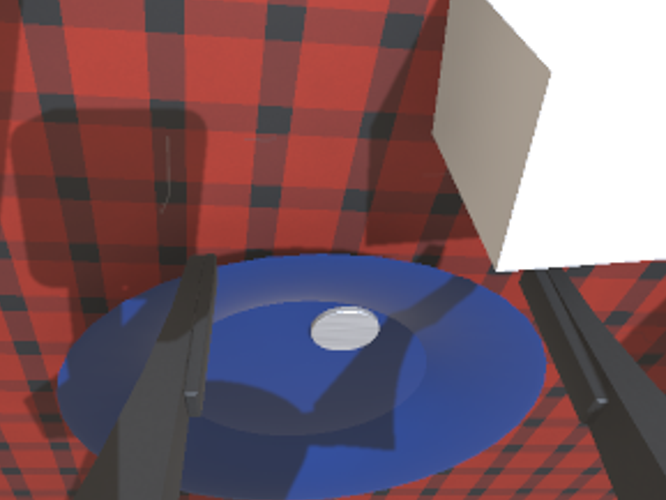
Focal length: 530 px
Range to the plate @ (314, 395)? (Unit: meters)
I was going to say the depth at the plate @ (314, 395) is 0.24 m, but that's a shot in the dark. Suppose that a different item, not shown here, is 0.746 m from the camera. 0.205
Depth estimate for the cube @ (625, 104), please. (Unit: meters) 0.074
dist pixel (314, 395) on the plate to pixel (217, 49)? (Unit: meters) 0.139
